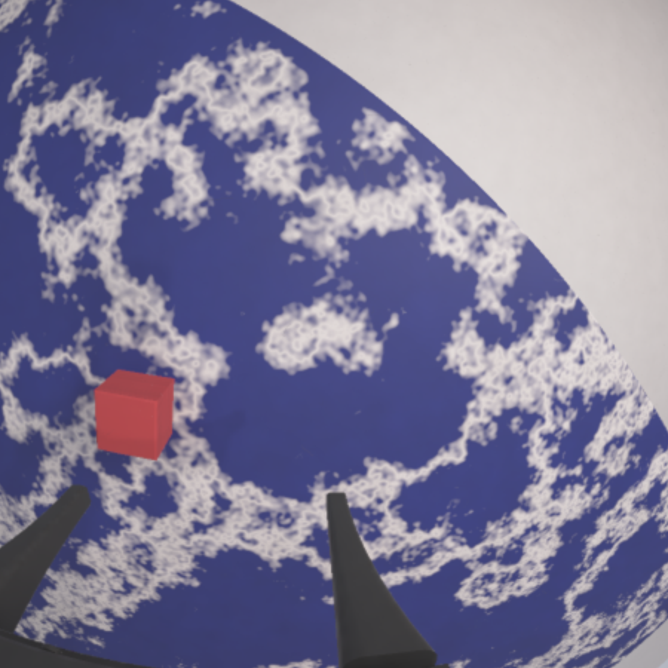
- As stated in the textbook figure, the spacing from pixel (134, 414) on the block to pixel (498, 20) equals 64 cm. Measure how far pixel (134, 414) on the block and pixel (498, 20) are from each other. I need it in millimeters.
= 640
